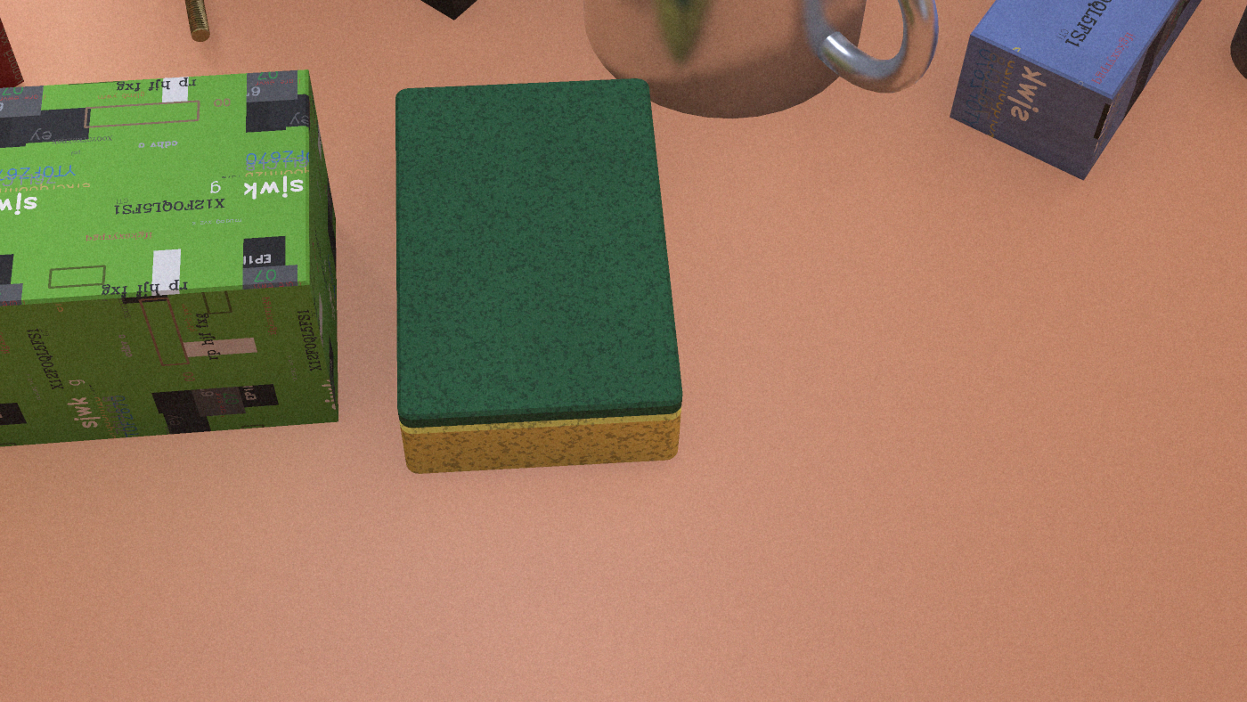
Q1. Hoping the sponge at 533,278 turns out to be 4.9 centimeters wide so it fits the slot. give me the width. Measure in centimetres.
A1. 7.4 centimetres

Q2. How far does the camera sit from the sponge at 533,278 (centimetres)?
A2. 49.4 centimetres

